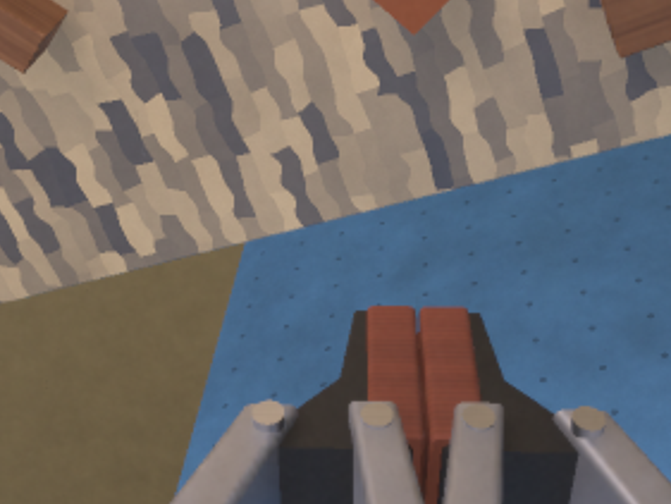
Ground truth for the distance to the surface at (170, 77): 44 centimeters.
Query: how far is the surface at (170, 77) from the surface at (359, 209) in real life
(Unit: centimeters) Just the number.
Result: 11.7
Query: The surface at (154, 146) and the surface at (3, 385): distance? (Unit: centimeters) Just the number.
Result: 167.4
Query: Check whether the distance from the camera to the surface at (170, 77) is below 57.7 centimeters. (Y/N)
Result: Y
